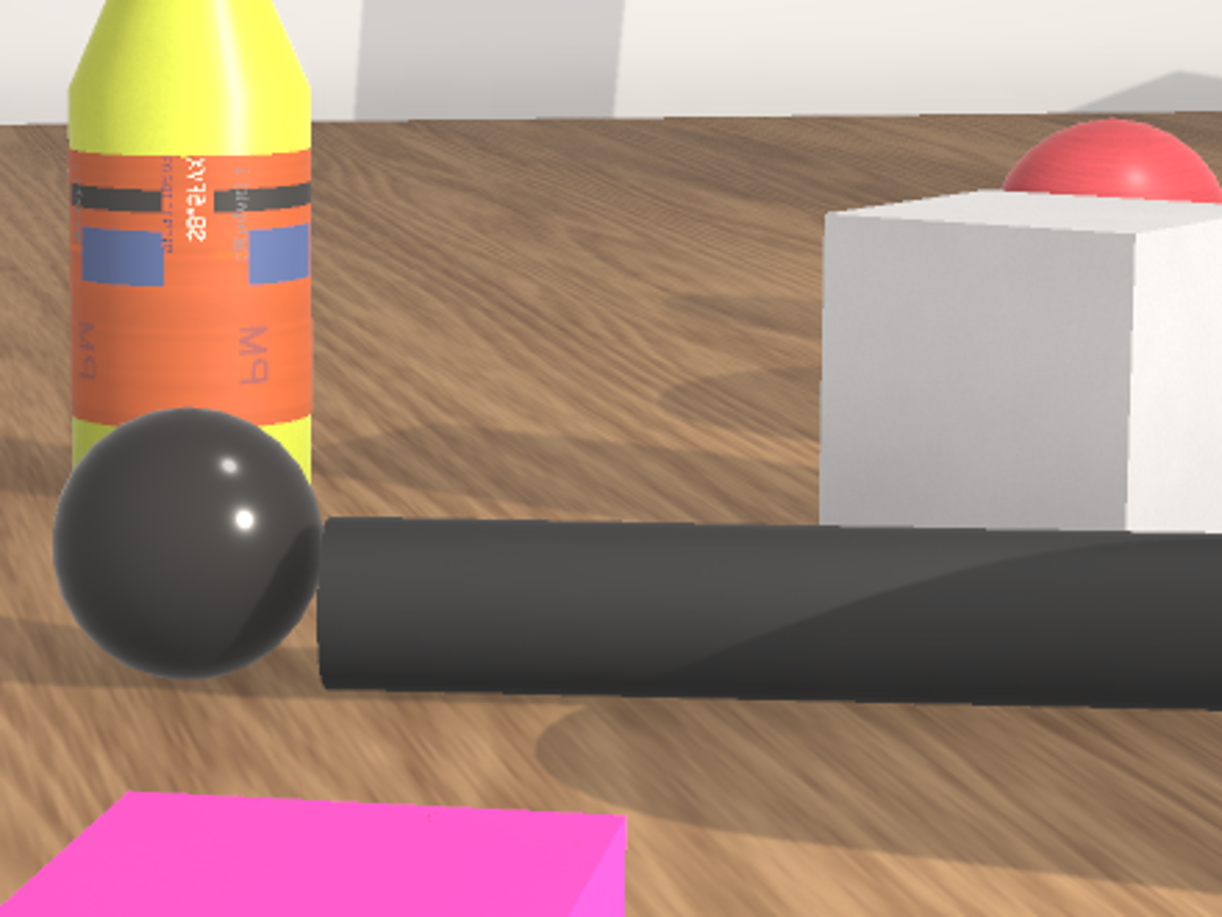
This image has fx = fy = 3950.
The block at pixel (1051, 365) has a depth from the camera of 66 cm.
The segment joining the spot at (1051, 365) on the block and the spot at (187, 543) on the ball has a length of 17 cm.
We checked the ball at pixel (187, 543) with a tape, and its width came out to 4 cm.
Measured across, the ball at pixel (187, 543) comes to 4 cm.
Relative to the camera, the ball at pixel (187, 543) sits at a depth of 58 cm.
